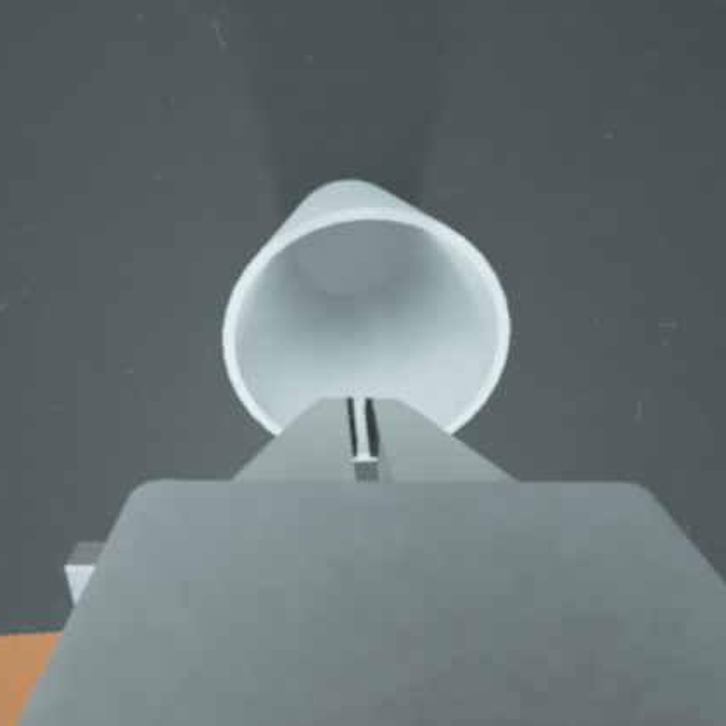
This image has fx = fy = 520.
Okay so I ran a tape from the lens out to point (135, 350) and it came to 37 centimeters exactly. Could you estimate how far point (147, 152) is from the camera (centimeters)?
30.3
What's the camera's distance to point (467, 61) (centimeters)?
29.3
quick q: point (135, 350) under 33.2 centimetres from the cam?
No.
